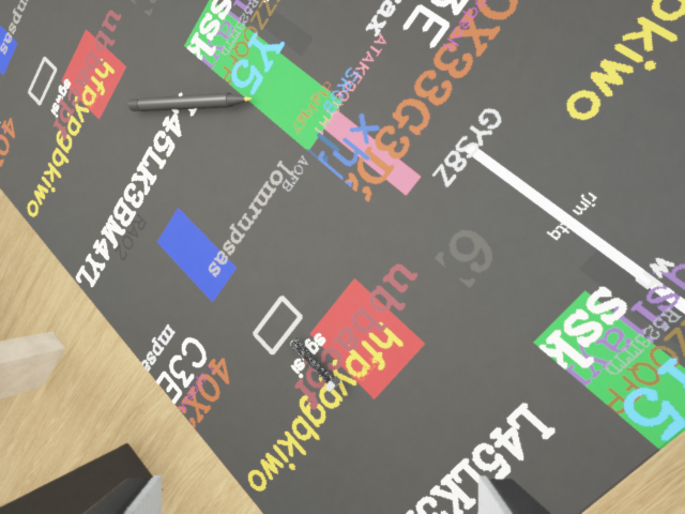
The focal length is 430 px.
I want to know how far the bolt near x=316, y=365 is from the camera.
25.4 cm or so.
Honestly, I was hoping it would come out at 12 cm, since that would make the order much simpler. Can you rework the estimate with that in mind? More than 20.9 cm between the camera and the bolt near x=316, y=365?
yes
